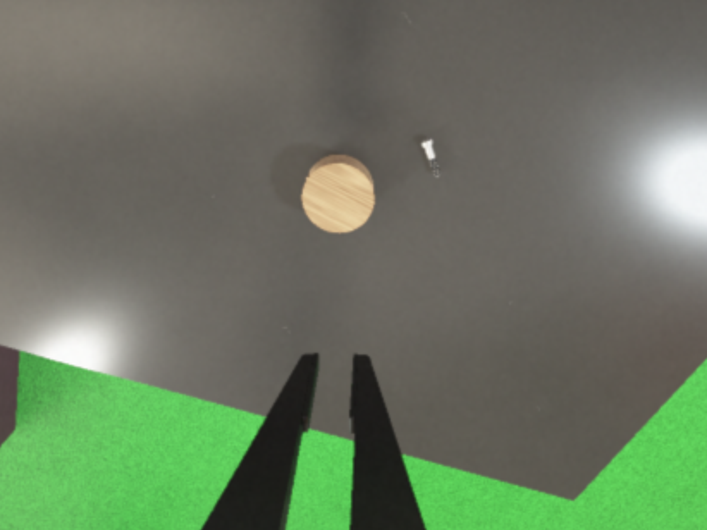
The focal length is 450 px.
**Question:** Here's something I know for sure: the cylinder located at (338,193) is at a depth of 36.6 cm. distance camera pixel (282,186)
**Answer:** about 39.6 cm

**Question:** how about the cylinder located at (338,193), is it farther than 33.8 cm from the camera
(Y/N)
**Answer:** Y

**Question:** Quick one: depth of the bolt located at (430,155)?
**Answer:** about 37.4 cm

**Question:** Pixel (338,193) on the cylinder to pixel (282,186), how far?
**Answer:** about 5.8 cm

